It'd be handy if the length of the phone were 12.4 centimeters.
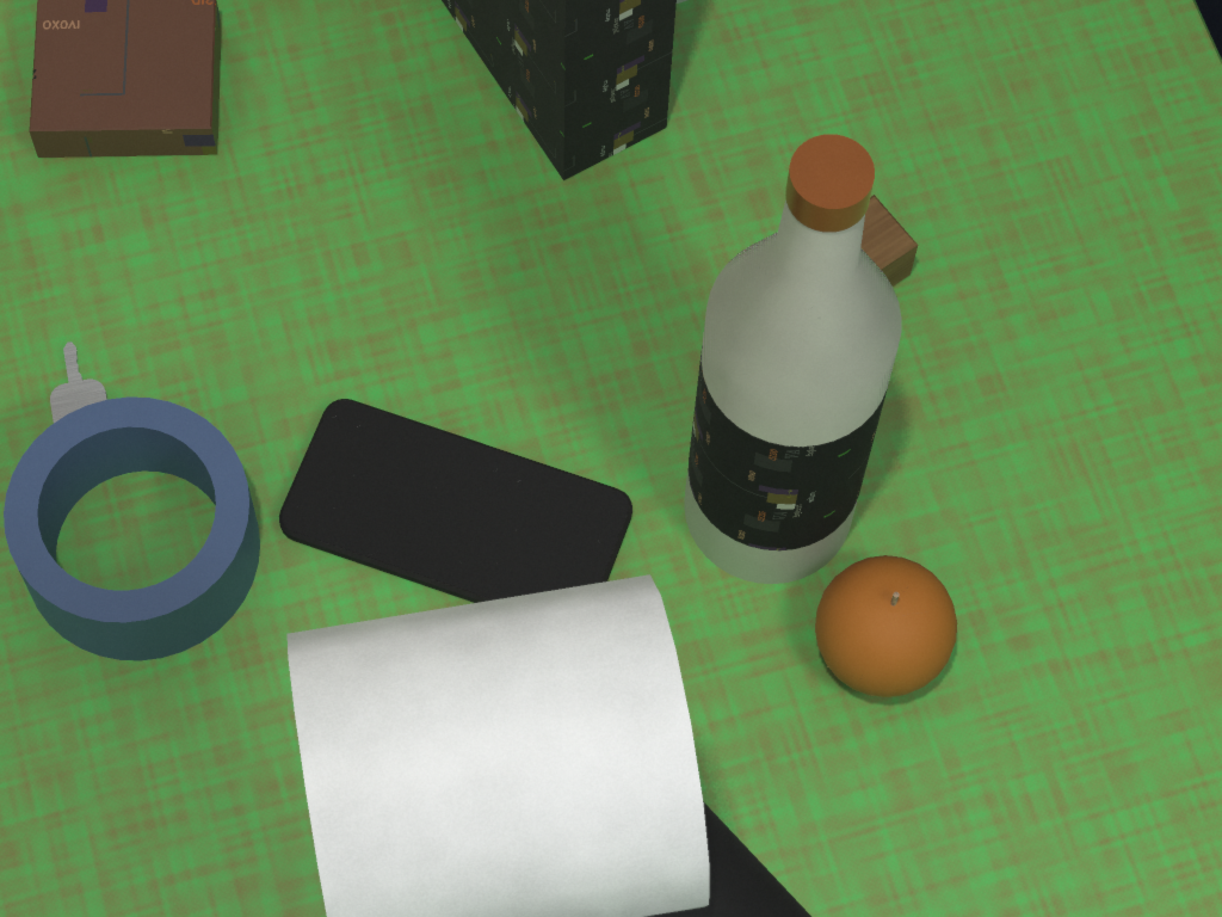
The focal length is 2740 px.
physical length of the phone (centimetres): 14.7
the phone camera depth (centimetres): 121.8
